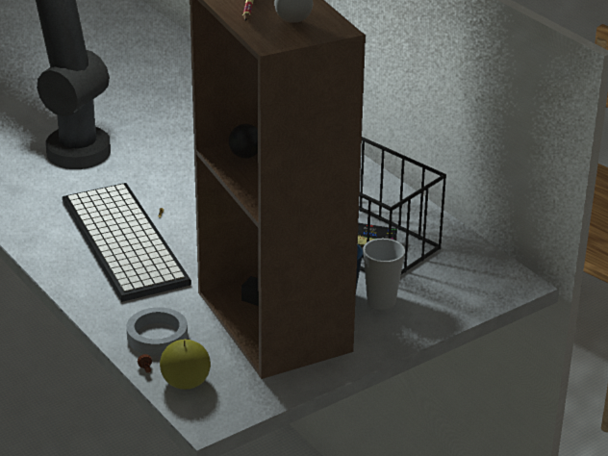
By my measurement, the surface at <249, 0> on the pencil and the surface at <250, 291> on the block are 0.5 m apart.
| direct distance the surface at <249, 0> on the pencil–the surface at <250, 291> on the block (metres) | 0.5 |
